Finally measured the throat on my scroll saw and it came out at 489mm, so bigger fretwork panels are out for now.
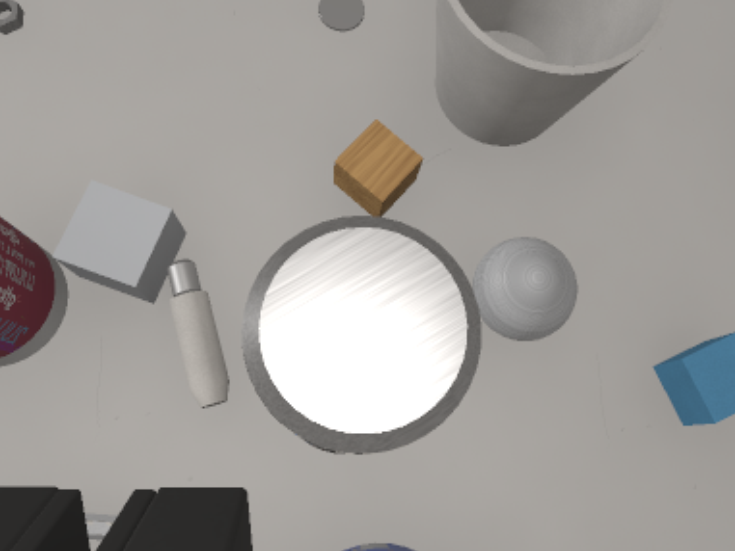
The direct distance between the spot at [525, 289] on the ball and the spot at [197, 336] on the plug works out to 120mm.
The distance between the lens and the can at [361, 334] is 163mm.
